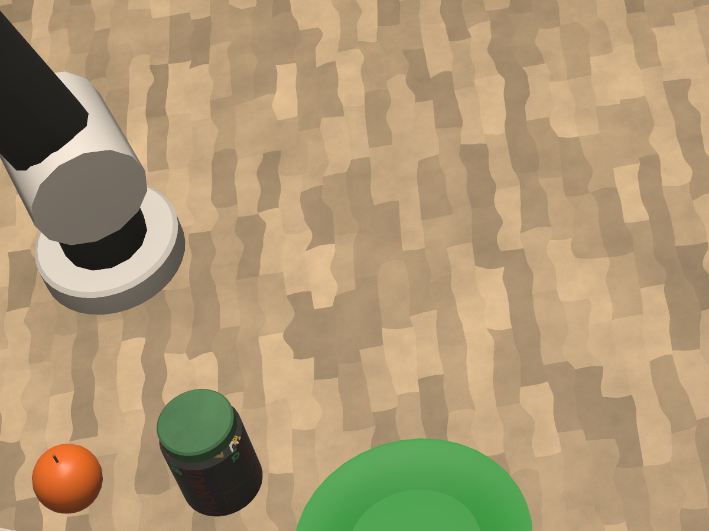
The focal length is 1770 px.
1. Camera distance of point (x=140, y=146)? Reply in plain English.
Point (x=140, y=146) sits 1.83m from the camera.
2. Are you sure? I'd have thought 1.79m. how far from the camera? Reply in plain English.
Point (x=140, y=146) sits 1.83m from the camera.
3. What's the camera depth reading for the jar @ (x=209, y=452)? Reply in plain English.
The distance from the camera to the jar @ (x=209, y=452) is 1.46m.
